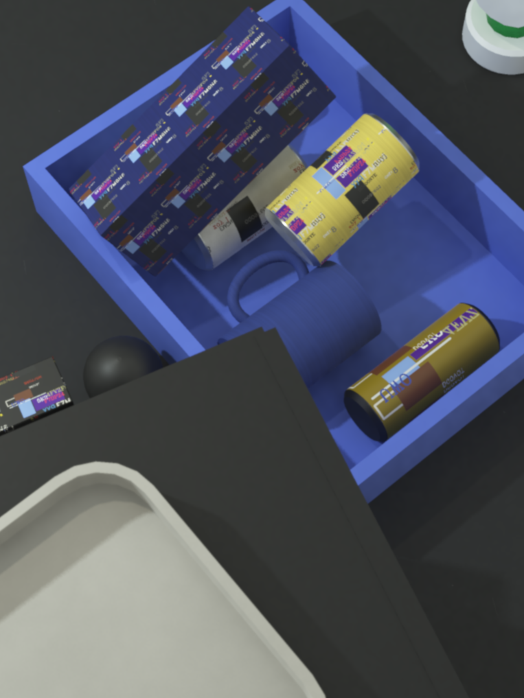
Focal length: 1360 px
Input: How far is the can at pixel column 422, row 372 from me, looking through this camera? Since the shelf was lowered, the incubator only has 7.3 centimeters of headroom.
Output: Maybe 110 centimeters.
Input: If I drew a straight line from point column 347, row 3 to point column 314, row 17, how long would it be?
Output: I get 11.4 centimeters.
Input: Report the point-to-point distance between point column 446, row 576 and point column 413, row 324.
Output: Straight line: 22.4 centimeters.
